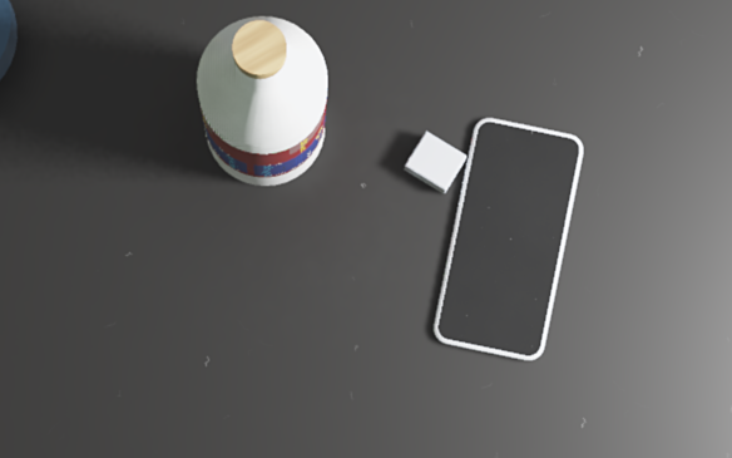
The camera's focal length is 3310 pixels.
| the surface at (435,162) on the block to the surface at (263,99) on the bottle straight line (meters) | 0.24 |
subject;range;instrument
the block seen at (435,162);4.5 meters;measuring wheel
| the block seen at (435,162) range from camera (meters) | 4.5 |
